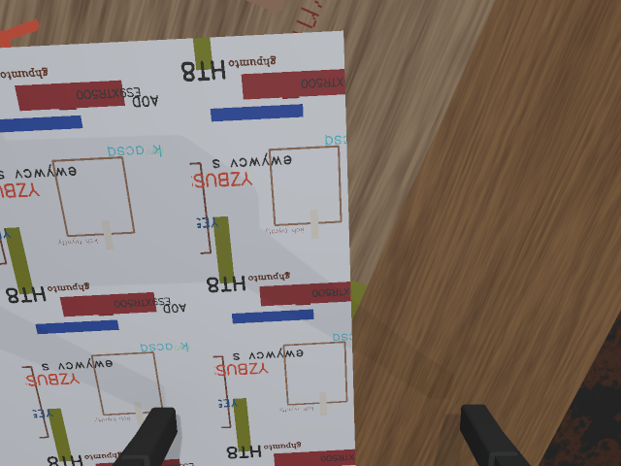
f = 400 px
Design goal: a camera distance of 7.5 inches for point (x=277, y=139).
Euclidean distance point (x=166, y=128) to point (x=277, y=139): 1.4 inches
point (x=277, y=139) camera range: 5 inches
